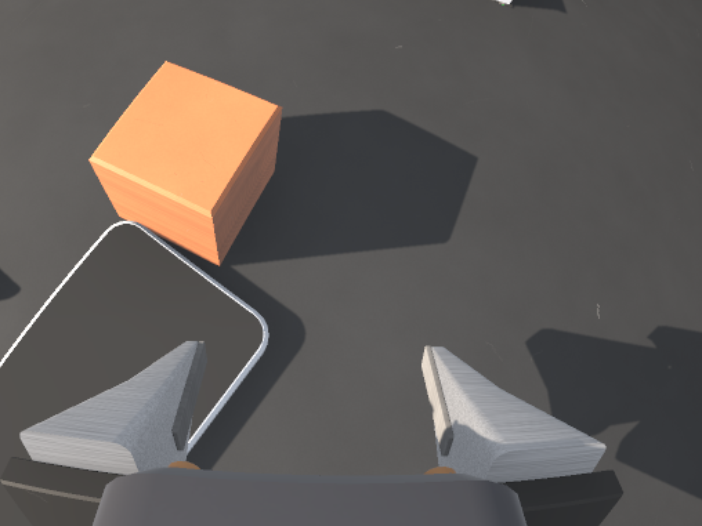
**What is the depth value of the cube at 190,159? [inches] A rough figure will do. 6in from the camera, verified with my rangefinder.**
6in

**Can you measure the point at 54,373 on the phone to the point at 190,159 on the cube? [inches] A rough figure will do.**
Around 4in

